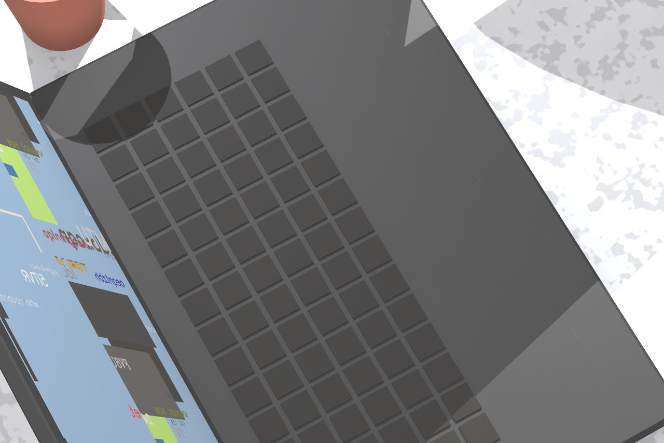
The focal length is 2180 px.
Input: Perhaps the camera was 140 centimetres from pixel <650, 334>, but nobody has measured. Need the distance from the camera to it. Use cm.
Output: 118.1 centimetres
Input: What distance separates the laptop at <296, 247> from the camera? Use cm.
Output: 118.3 centimetres
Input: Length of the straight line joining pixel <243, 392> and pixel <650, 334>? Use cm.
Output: 22.2 centimetres
